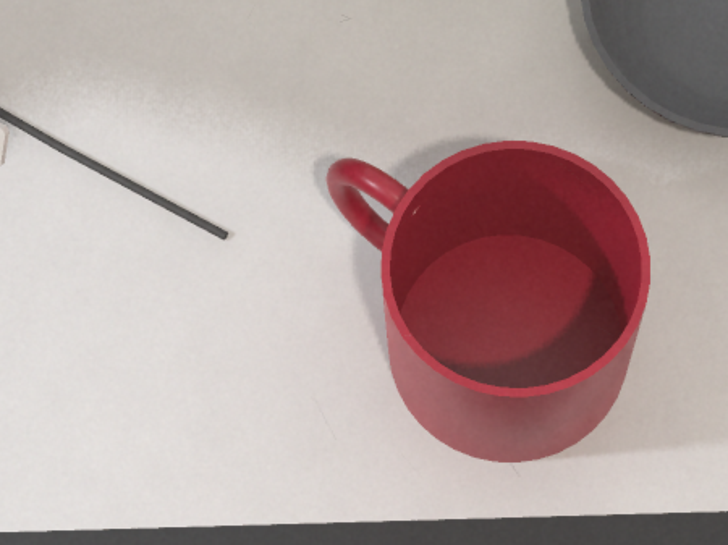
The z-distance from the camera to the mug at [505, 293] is 32.4 inches.
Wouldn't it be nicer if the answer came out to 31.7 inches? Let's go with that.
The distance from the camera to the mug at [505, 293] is 32.4 inches.
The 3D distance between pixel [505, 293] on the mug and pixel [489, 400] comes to 4.1 inches.
